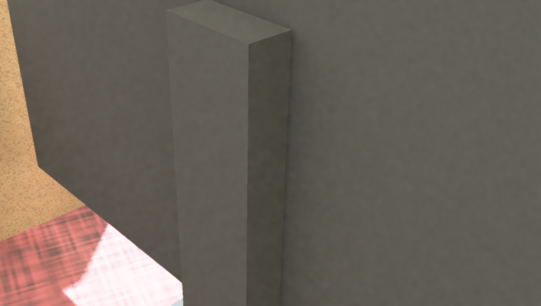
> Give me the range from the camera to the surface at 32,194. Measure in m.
about 0.59 m
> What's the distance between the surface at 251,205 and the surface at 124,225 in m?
about 0.197 m
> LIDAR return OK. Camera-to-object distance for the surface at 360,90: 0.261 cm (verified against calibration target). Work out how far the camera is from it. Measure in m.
0.261 cm can't be right. It looks like about 0.261 m.
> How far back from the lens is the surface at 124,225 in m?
about 0.471 m
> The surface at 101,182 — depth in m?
about 0.473 m
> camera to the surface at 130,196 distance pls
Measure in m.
about 0.447 m
